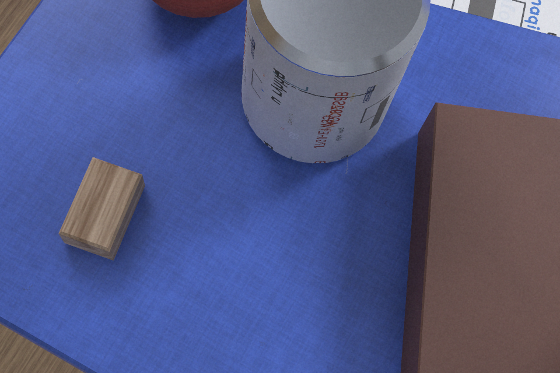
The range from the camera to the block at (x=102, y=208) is 419 millimeters.
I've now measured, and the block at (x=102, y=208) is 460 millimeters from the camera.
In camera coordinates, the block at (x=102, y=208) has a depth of 460 millimeters.
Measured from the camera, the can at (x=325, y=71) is 386 millimeters away.
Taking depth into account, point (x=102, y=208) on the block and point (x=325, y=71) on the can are 145 millimeters apart.
